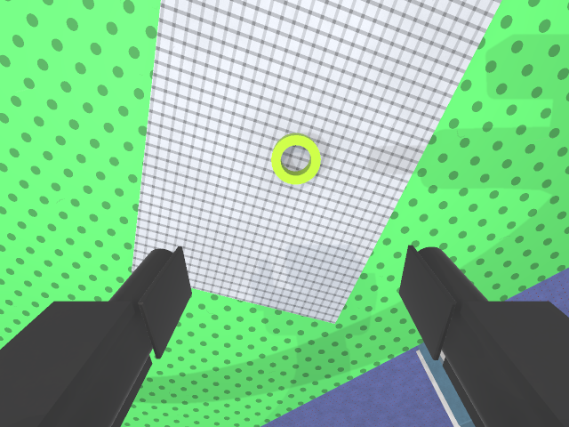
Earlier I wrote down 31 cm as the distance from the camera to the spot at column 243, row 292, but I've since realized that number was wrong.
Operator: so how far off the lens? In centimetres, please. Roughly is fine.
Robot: 37
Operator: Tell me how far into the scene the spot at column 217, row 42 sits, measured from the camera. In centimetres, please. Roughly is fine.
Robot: 26
